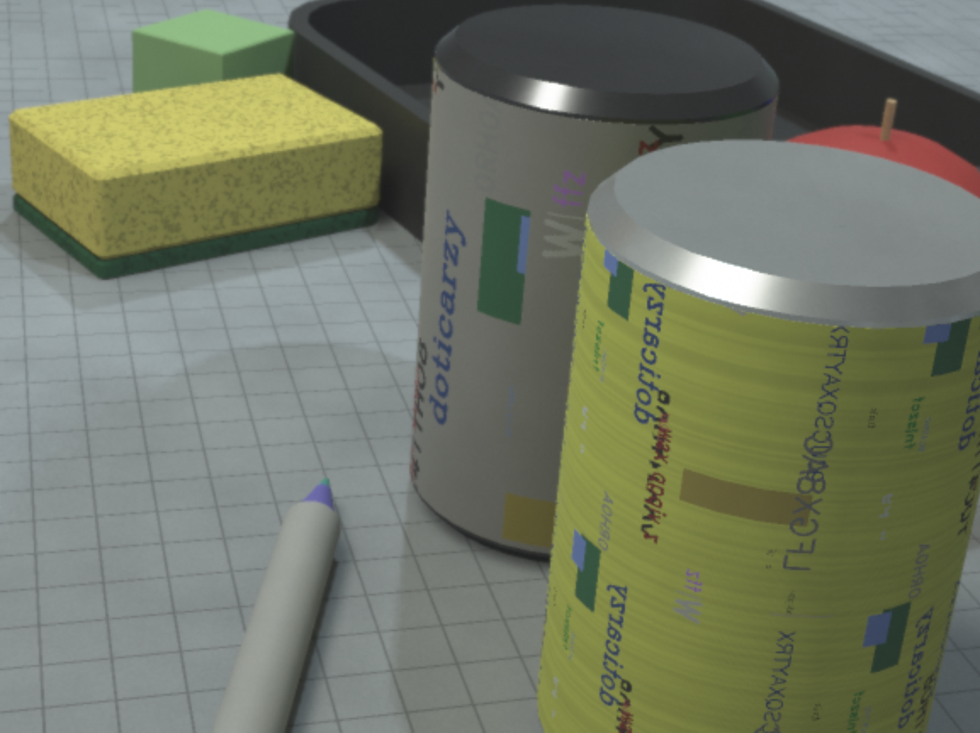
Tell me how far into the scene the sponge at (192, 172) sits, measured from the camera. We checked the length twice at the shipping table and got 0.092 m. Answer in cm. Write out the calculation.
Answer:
Actual size: about 9.2 cm (as stated)
Edges: (14, 200), (381, 151)
Size in pixels = sqrt((381 - 14)^2 + (200 - 151)^2) = 370 px
Focal length: about 1710 px
Depth = focal length * actual size / size in pixels = 1710 * 9.2 / 370 = 42.5 cm
